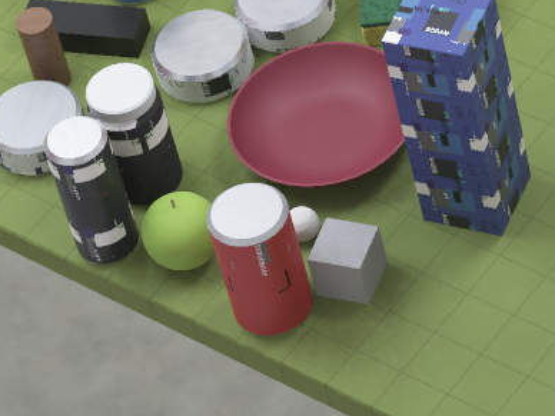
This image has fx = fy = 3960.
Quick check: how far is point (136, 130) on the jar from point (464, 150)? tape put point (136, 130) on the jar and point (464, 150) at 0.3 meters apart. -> It comes to 0.3 meters.
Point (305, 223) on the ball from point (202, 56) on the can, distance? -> It comes to 0.2 meters.
